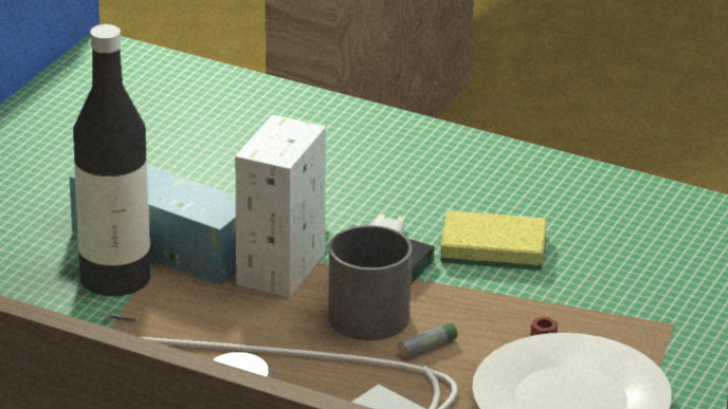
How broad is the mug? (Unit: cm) 9 cm
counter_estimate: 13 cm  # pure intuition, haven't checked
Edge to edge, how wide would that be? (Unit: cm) 9 cm
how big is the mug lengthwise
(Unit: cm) 12 cm
